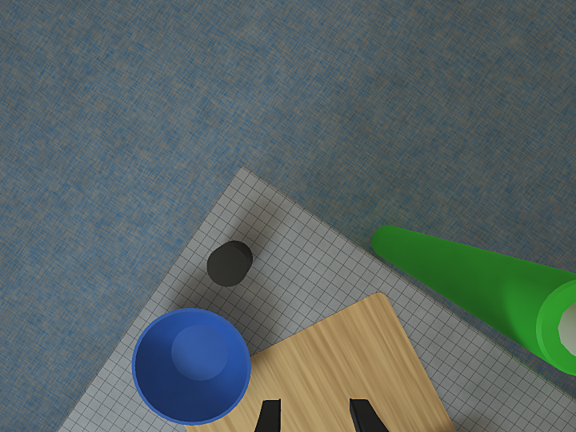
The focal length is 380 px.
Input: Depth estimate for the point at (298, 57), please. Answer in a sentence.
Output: Along the camera's viewing axis, the point at (298, 57) is 1.018 m out.
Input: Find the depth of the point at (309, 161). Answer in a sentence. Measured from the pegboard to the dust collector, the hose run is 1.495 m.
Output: Along the camera's viewing axis, the point at (309, 161) is 1.03 m out.
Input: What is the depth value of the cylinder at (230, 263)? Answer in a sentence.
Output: The camera sees the cylinder at (230, 263) at a depth of 0.319 m.
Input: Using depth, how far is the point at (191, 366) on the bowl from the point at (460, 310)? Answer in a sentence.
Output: A string stretched from the point at (191, 366) on the bowl to the point at (460, 310) would measure 0.895 m.
